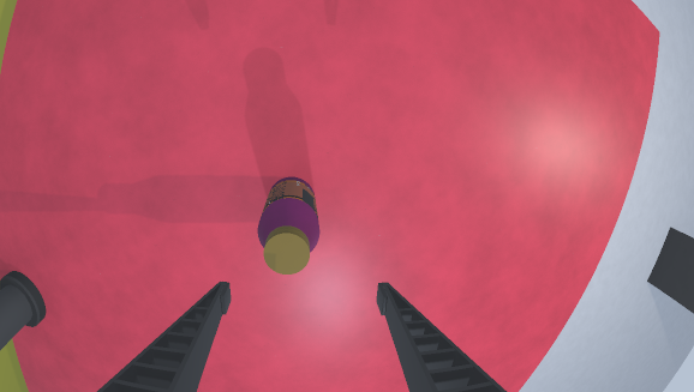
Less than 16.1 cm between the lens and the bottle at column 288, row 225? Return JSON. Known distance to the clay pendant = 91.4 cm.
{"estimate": false}
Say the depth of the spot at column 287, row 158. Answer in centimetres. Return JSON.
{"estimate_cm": 31.8}
